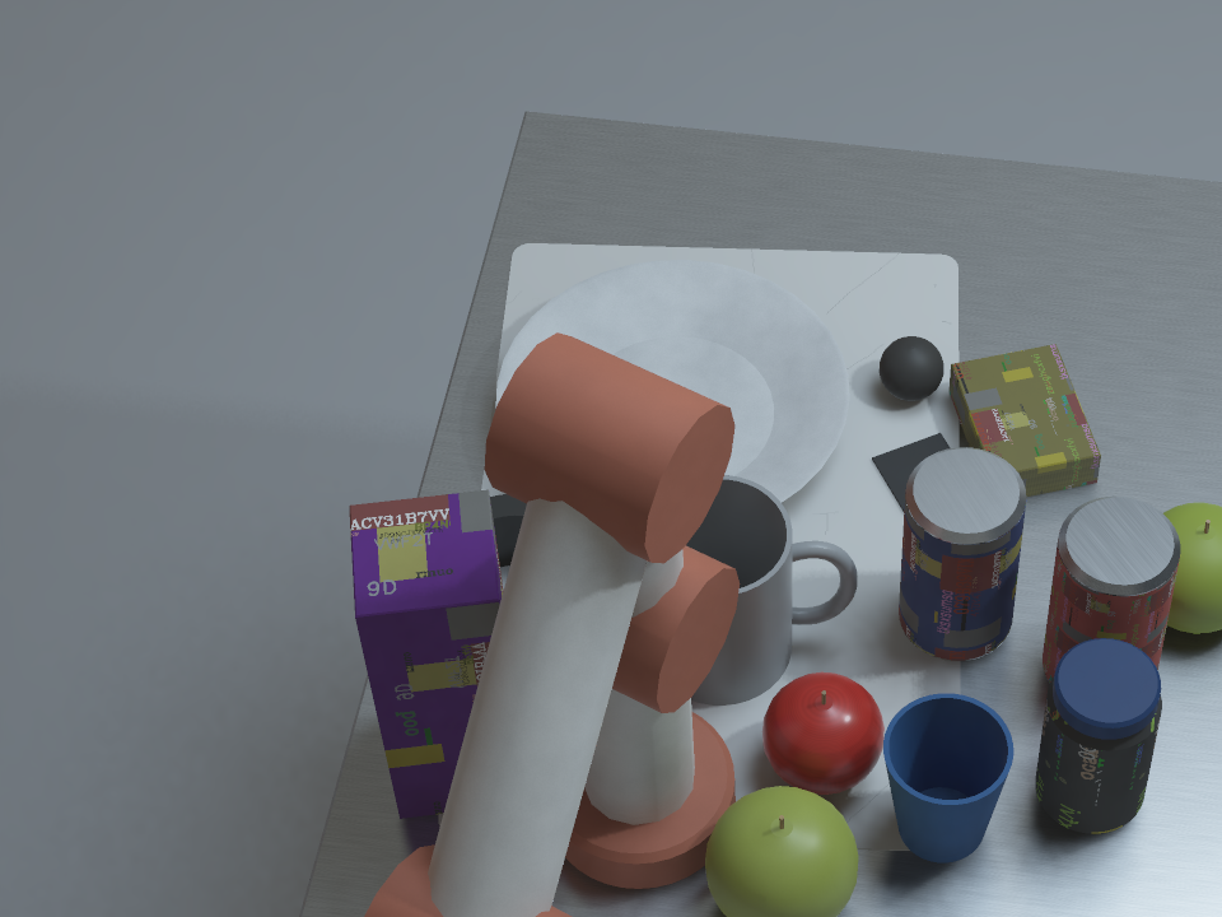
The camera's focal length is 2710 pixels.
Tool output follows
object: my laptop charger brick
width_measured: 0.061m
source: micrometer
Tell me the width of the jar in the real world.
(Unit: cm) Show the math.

Depth ≈ 142.5 cm
Opposite edges: (1042, 724), (1153, 746)
Span in the image = √((1153 − 1042)² + (746 − 724)²) = 113 px
Actual span = depth × span in the image / focal length = 142.5 × 113 / 2710 = 5.9 cm
